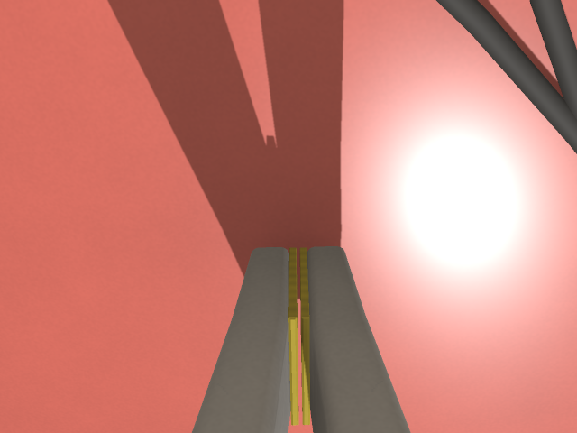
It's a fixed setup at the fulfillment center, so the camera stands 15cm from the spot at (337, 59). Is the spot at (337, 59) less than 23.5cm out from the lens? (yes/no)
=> yes
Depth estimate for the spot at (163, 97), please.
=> 16cm
